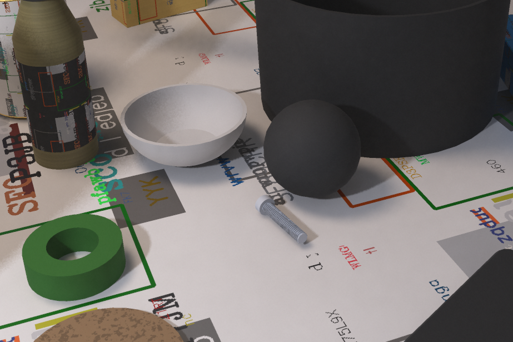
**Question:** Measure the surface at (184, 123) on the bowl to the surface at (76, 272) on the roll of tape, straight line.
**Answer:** about 195 mm

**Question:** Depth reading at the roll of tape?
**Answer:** about 507 mm

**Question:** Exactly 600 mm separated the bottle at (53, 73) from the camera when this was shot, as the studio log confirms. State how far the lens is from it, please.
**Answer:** 600 mm

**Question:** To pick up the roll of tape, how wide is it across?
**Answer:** about 59 mm

